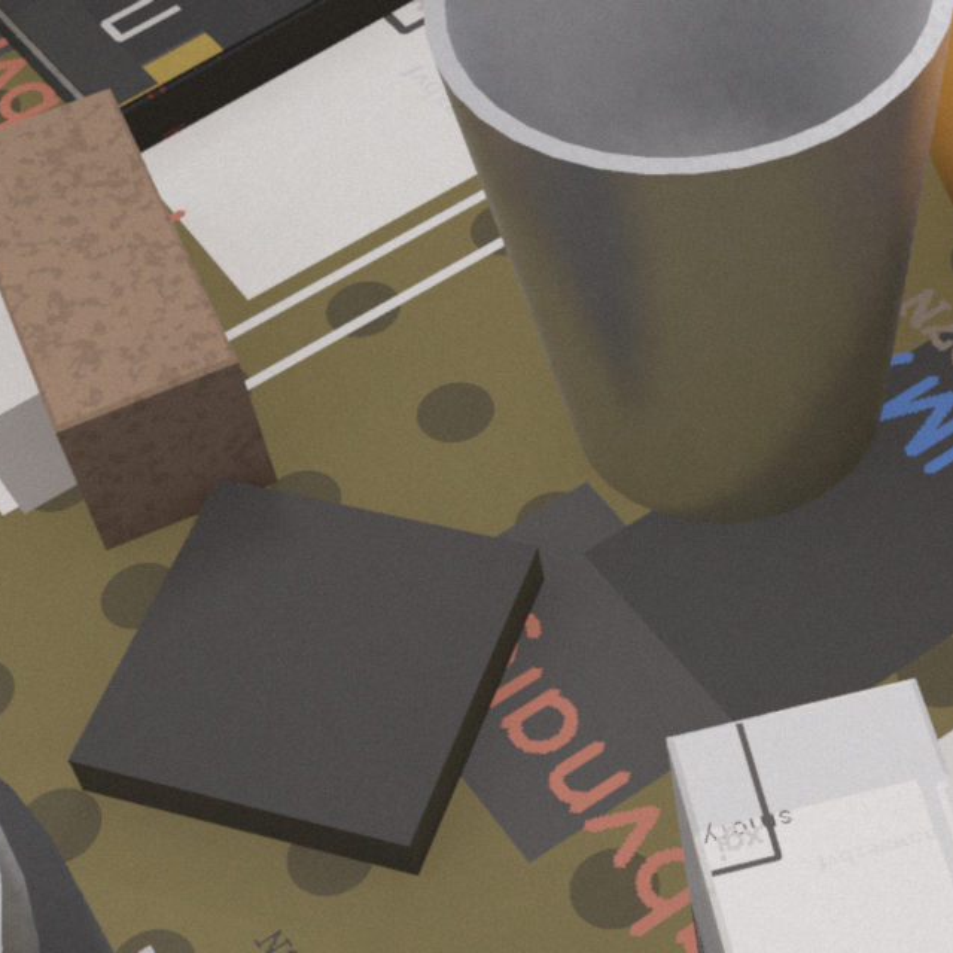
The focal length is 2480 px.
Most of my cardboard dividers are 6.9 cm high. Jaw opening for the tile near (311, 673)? 5.7 cm
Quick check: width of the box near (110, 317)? 3 cm
